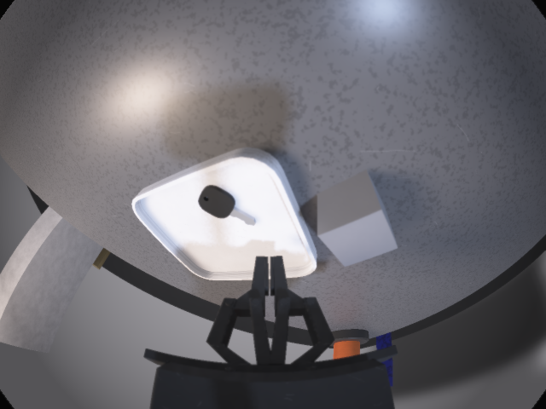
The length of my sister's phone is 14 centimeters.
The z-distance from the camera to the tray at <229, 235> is 16.5 centimeters.
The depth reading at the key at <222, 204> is 13.8 centimeters.
